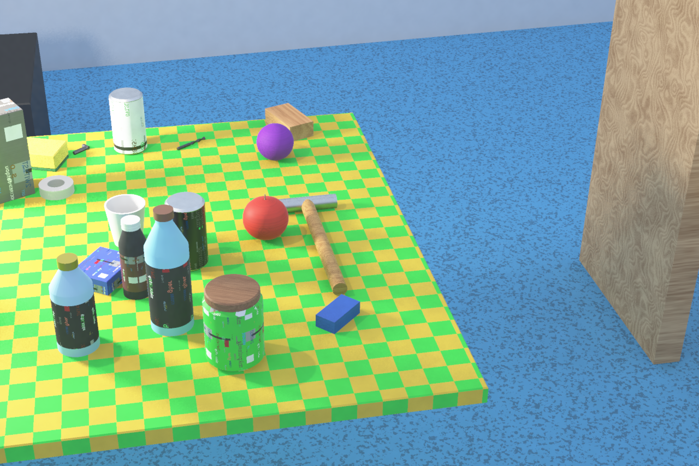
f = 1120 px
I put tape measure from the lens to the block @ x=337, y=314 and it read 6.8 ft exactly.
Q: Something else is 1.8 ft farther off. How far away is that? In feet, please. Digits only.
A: 8.6
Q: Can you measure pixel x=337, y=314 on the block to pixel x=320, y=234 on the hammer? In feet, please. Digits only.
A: 0.9
